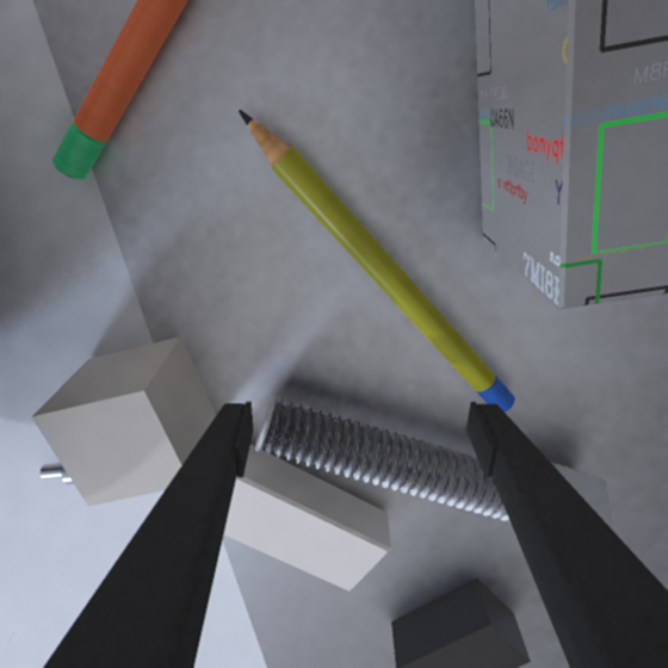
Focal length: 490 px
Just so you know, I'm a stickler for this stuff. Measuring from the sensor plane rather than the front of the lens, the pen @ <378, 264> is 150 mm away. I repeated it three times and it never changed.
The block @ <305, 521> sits 181 mm from the camera.
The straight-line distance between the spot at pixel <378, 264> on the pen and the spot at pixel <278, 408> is 59 mm.
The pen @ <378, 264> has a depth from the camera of 150 mm.
